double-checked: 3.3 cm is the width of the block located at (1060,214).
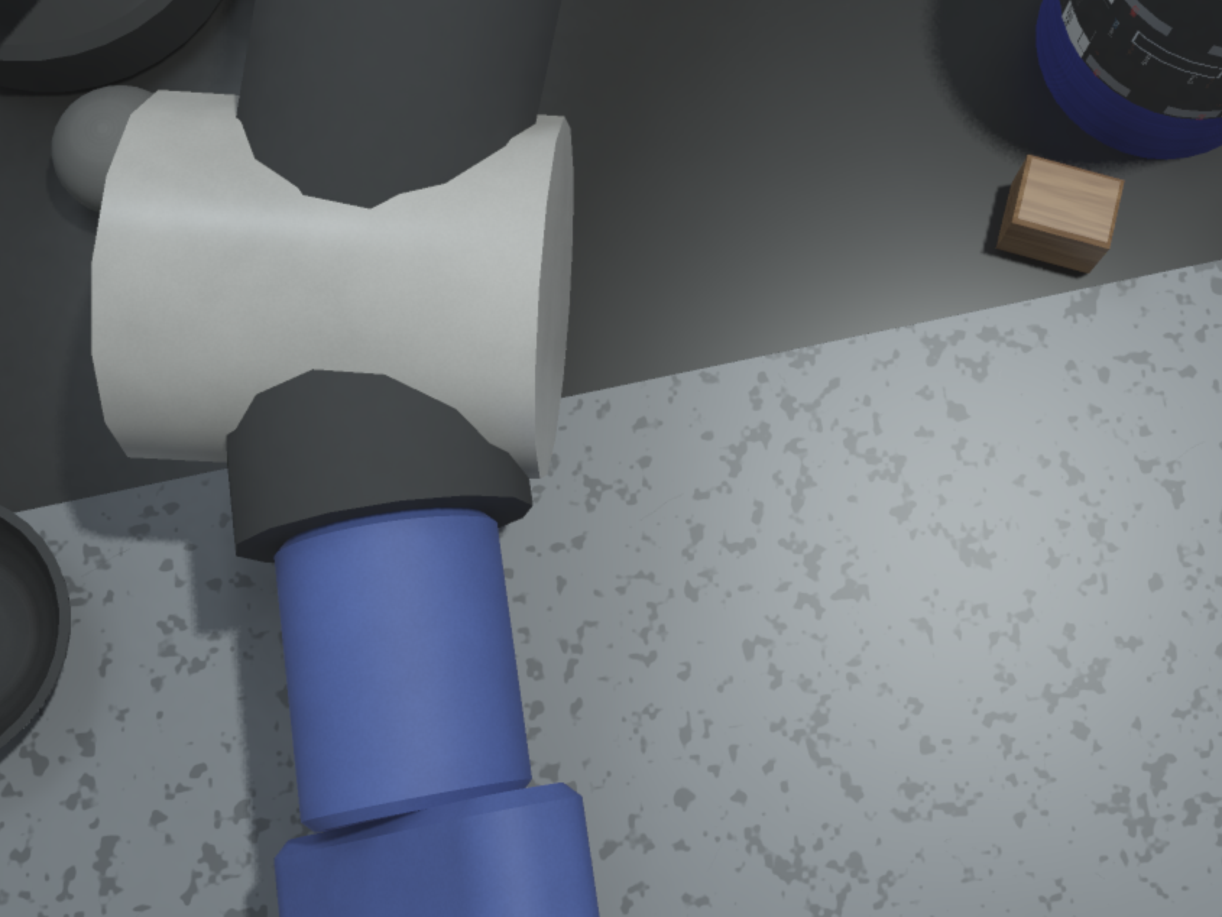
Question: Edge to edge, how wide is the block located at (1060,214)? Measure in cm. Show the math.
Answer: Physical size ≈ 3.3 cm (as stated)
Answer: 3.3 cm
